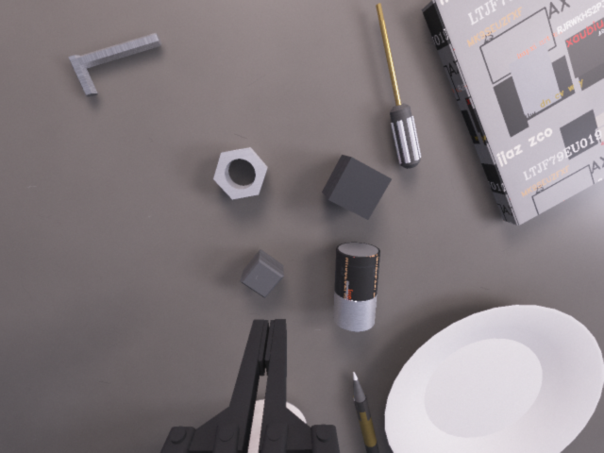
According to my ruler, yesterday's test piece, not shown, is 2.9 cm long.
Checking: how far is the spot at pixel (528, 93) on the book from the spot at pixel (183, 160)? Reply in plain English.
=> Around 24.4 cm, point to point.
